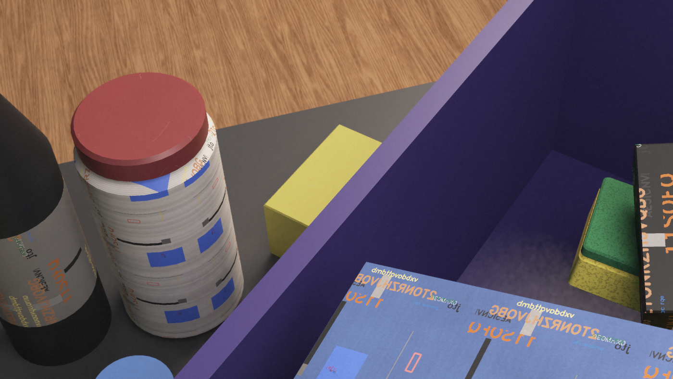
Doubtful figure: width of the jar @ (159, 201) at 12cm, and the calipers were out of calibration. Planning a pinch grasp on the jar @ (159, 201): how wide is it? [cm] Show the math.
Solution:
Depth: about 51.0 cm
Edge pixels: (97, 227), (225, 182)
Size in pixels = sqrt((225 - 97)^2 + (227 - 182)^2) = 136 px
Focal length: about 970 px
Physical size = depth * size in pixels / focal length = 51.0 * 136 / 970 = 7.2 cm
